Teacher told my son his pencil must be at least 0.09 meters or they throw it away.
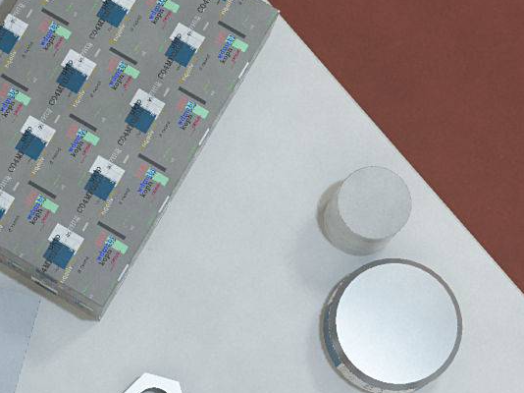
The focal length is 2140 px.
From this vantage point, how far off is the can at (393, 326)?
1.36 meters

